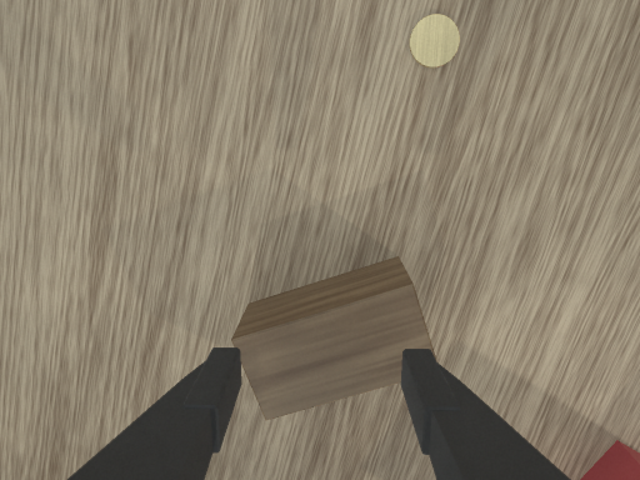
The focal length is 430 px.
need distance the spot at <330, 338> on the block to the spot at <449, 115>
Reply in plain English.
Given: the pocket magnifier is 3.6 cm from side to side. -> Measured point to point, the spot at <330, 338> on the block and the spot at <449, 115> are 9.8 cm apart.
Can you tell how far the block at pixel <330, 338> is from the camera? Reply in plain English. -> The range from the camera to the block at pixel <330, 338> is 15.5 cm.
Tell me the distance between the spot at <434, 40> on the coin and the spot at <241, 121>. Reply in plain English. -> In the real scene, the spot at <434, 40> on the coin and the spot at <241, 121> are separated by 8 cm, point to point.
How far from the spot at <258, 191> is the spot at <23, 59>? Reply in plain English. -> The spot at <23, 59> and the spot at <258, 191> are 10.4 cm apart.
